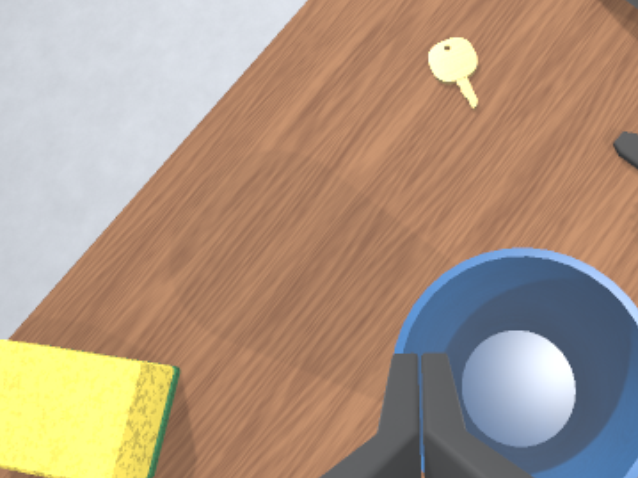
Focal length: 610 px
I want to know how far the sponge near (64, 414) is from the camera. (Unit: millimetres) 313 millimeters.
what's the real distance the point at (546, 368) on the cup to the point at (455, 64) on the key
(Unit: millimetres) 177 millimeters.
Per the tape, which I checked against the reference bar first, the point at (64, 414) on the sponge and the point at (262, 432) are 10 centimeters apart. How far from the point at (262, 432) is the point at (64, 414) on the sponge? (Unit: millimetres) 100 millimeters.
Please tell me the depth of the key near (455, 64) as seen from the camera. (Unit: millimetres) 373 millimeters.
